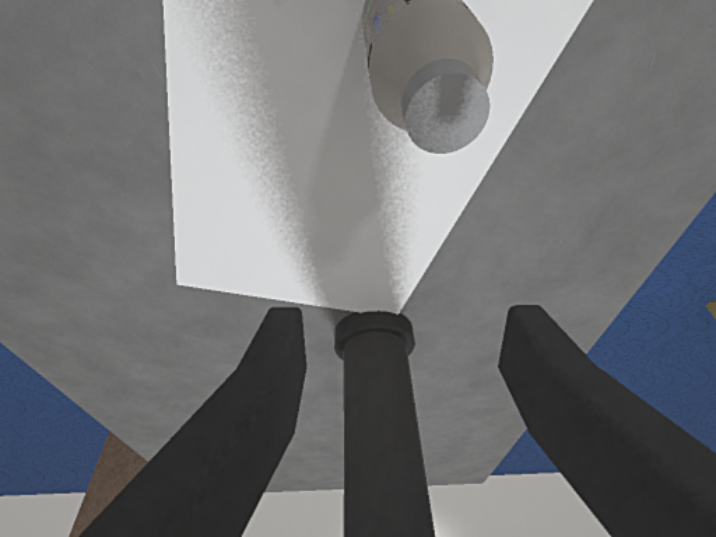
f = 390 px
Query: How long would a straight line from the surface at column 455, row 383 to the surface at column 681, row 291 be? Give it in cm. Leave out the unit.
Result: 202.3
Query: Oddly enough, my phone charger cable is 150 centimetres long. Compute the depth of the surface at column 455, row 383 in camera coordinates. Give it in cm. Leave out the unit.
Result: 55.5
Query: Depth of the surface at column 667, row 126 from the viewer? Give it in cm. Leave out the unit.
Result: 27.7
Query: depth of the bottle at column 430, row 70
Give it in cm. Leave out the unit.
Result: 13.6
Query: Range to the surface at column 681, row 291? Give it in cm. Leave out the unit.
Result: 195
